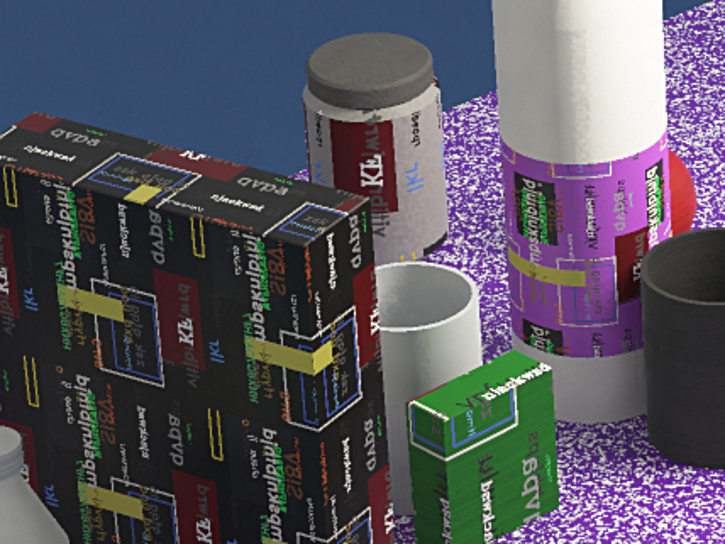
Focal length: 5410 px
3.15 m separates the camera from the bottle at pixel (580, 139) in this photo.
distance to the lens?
3.15 m.
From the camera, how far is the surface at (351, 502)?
2.88 m.
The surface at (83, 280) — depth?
2.89 m.
